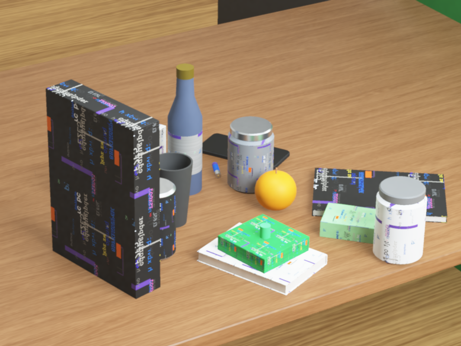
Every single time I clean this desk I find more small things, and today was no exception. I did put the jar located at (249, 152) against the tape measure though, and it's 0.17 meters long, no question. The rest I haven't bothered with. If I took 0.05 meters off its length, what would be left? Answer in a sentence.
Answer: That would be 0.12 meters.
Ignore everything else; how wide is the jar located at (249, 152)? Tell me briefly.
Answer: 0.1 meters wide.
